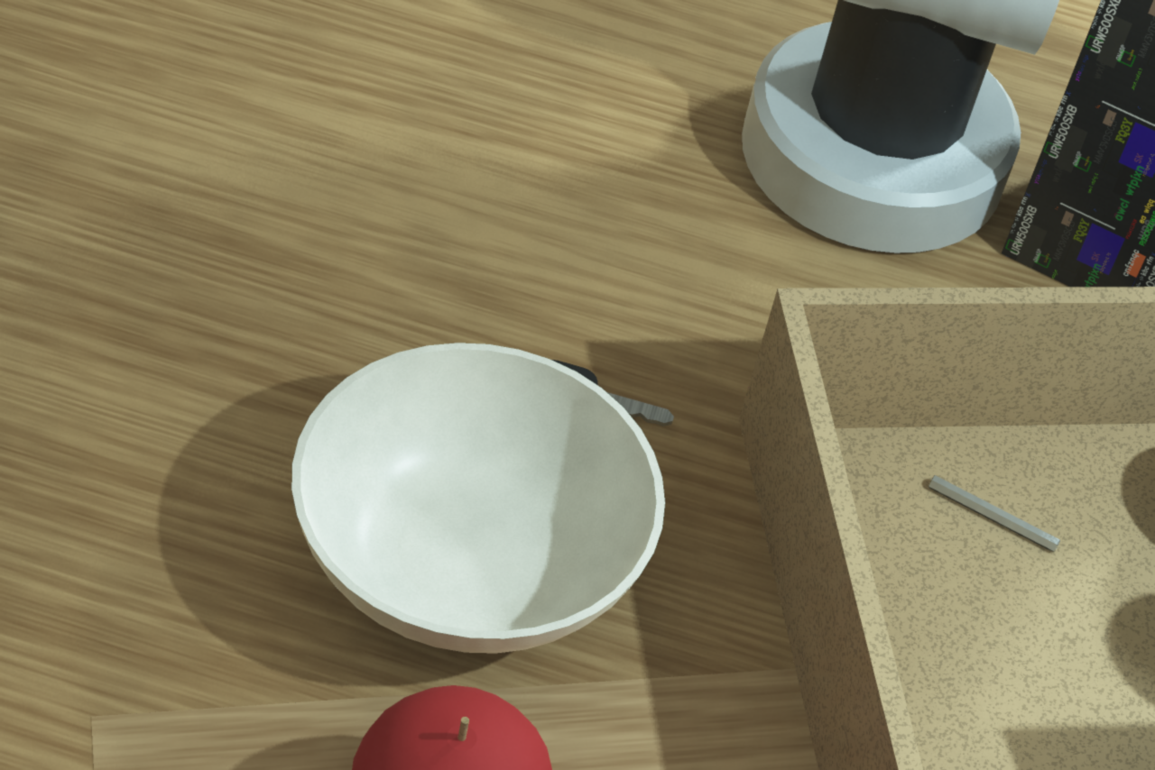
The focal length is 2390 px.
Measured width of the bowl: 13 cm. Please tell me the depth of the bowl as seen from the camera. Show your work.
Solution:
Real size = 13.0 cm (as stated)
Opposite edges: (299, 438), (650, 556)
Apparent size = √((650 − 299)² + (556 − 438)²) = 370 px
Distance from the camera = focal length × real size ÷ apparent size = 2390 × 13.0 ÷ 370 = 84.0 cm
